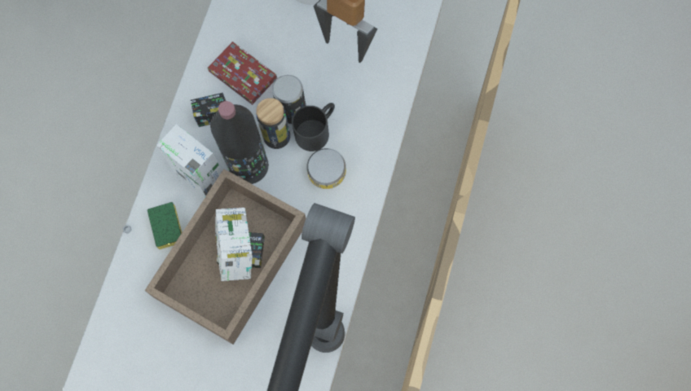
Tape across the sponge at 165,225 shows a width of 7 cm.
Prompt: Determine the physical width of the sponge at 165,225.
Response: Width-wise, the sponge at 165,225 comes in at 7 cm.

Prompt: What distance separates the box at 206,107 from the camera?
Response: Measured from the camera, the box at 206,107 is 215 cm away.

